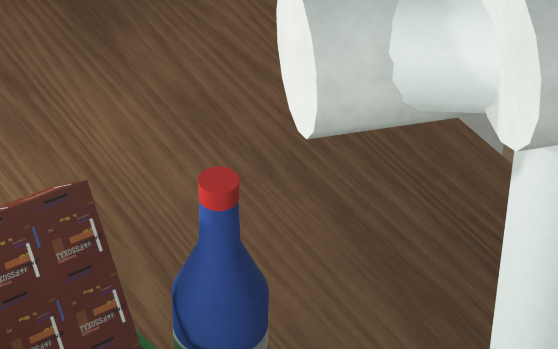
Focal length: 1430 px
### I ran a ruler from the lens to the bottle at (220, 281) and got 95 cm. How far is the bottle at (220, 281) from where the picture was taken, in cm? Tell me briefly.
The camera is 95 cm from the bottle at (220, 281).

